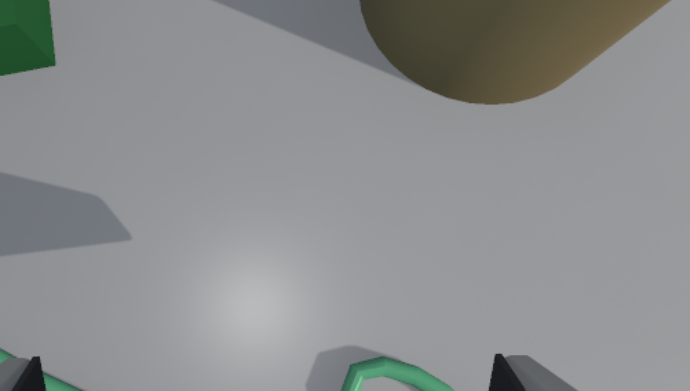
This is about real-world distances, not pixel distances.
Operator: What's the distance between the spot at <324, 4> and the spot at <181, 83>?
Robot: 5.9 centimeters
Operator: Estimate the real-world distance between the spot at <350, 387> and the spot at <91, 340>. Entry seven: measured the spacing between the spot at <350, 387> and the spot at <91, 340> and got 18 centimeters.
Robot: 18 centimeters
